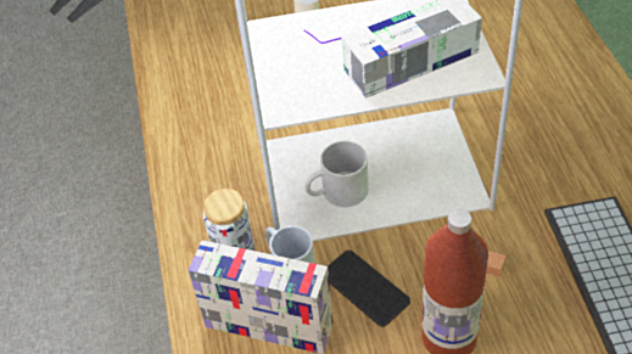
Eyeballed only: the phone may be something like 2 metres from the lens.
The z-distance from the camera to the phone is 1.5 metres.
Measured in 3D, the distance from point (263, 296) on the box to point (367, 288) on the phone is 0.2 metres.
